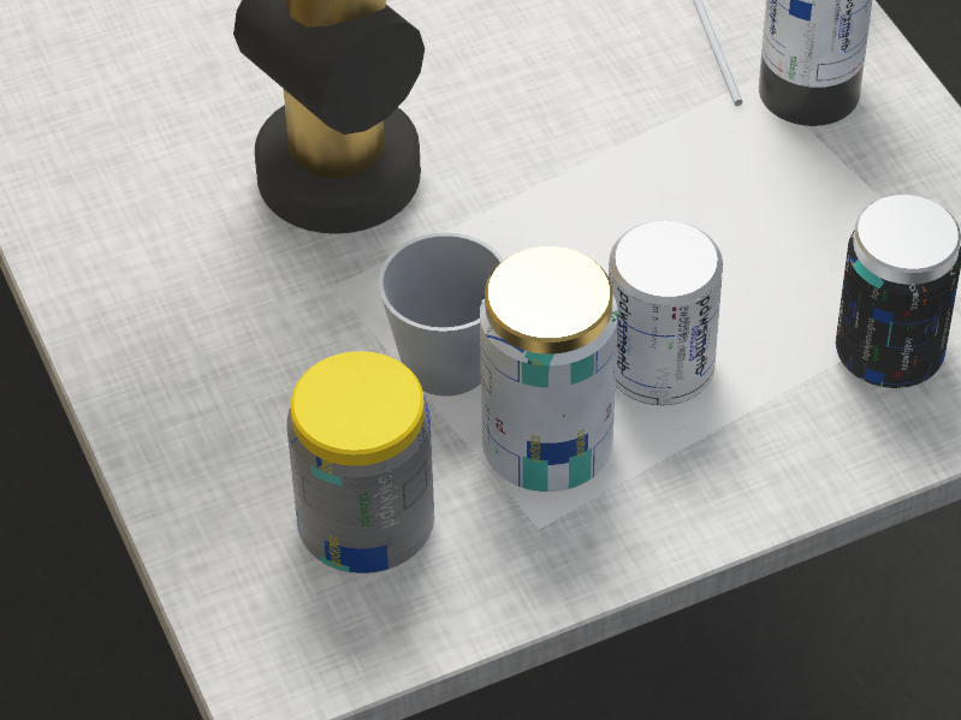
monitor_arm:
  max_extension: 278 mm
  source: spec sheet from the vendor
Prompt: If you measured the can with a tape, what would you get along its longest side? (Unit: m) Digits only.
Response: 0.13

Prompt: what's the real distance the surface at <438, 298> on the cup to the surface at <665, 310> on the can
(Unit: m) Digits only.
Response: 0.18

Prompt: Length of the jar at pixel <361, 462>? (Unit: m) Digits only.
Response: 0.14

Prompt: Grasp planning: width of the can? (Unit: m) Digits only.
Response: 0.07

